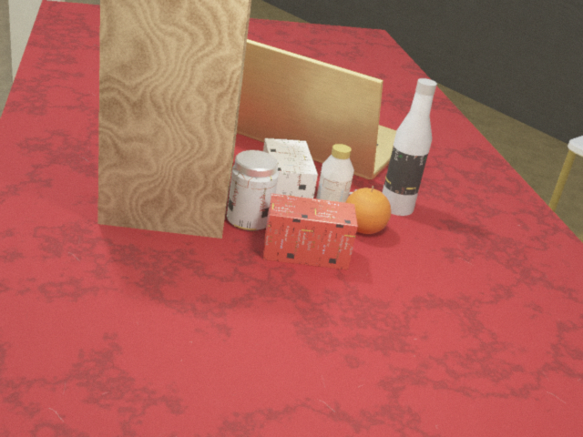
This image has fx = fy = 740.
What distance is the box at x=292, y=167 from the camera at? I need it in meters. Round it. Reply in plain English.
It's about 1.22 m away.

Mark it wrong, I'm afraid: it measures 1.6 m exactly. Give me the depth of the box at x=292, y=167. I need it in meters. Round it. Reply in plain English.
The camera is 1.6 m from the box at x=292, y=167.

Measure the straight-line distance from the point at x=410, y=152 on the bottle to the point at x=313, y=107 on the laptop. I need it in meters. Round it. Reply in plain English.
It comes to 0.27 m.

